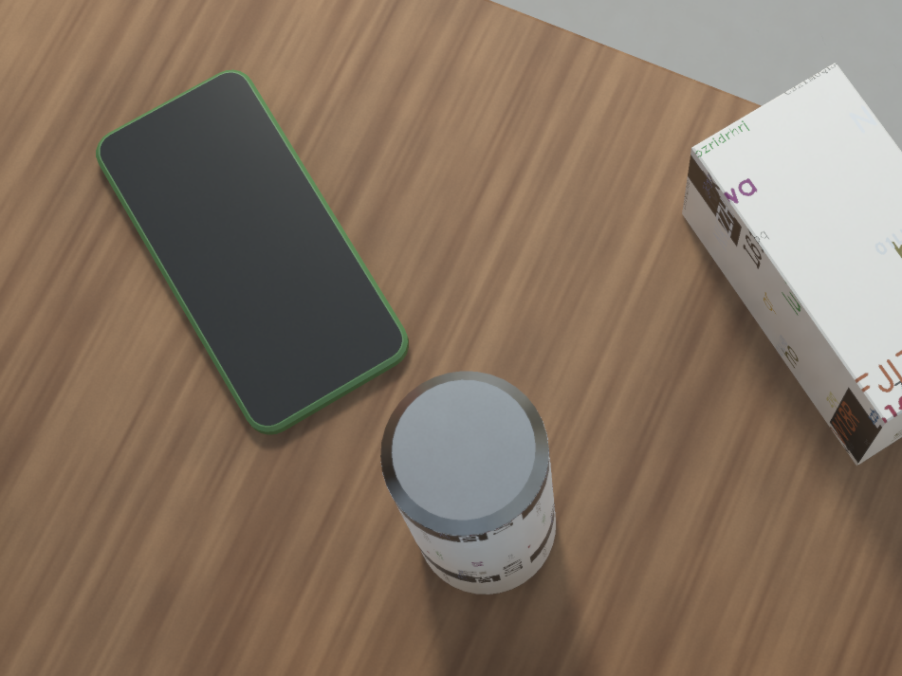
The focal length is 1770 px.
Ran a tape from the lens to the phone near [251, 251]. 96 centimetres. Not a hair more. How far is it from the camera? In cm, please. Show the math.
Distance from the camera: about 96.0 cm (your figure)
Answer: 96.0 cm
